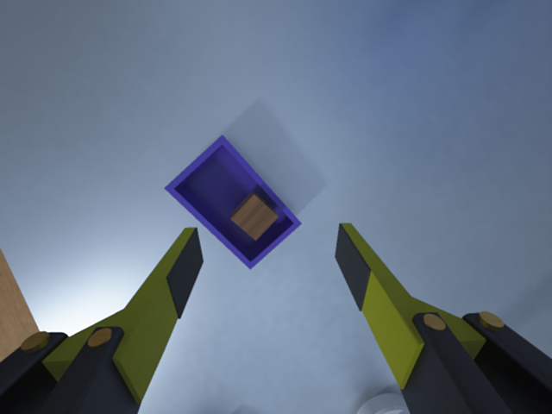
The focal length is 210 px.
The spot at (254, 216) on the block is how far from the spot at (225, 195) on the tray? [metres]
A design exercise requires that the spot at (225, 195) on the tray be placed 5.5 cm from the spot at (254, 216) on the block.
approximately 0.045 m
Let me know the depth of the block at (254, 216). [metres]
approximately 0.197 m
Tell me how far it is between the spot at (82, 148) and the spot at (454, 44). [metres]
approximately 0.392 m
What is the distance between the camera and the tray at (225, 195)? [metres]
approximately 0.221 m
